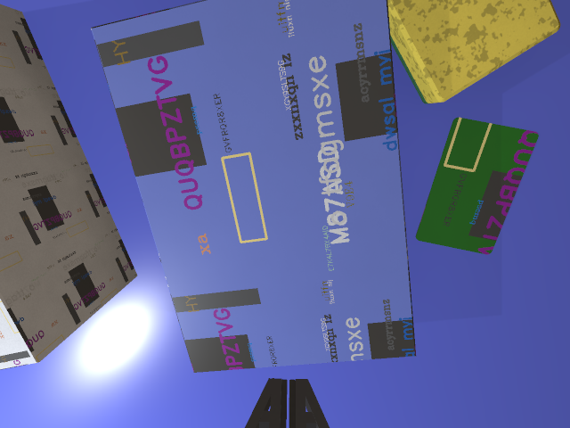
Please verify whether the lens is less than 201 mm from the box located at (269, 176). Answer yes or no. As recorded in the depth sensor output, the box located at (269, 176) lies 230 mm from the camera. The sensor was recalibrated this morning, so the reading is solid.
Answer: no
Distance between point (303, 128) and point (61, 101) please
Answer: 240 mm
